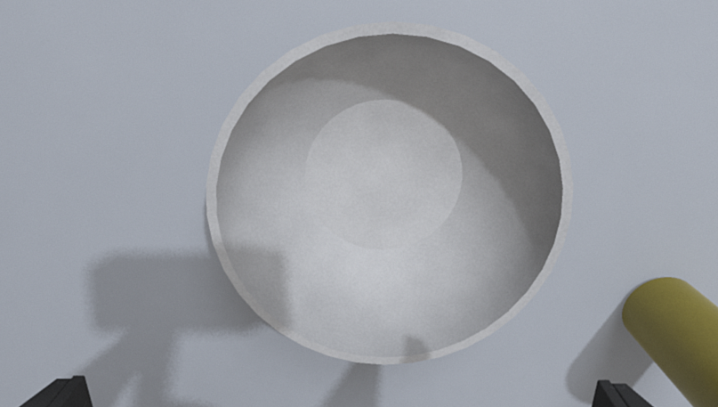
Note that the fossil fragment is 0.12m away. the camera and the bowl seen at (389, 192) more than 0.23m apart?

No.

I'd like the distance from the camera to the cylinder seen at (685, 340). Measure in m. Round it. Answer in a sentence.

The cylinder seen at (685, 340) is at a depth of 0.17m.

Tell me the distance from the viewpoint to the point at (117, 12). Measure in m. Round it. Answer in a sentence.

The point at (117, 12) sits 0.16m from the camera.

